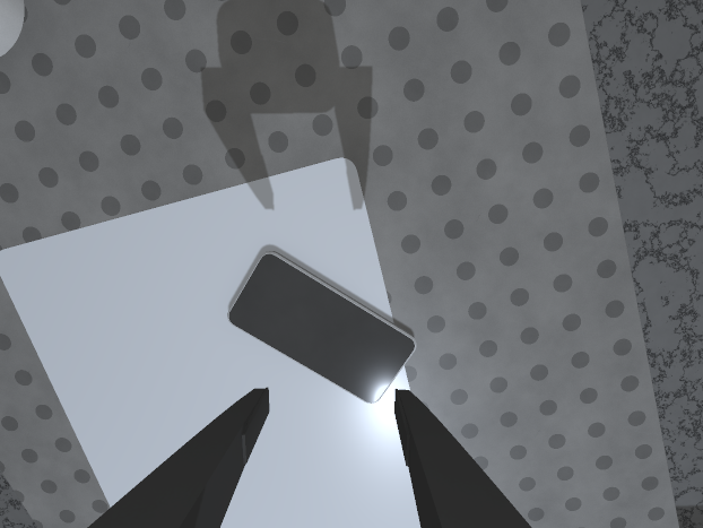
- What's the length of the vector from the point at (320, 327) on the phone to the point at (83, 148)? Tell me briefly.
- Straight line: 0.247 m.
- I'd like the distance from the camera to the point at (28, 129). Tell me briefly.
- Close to 0.233 m.
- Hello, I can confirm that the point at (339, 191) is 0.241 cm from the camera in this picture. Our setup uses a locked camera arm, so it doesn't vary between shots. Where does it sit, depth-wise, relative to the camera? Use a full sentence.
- I think there's been a mix-up: it looks like 0.241 m, not 0.241 cm.
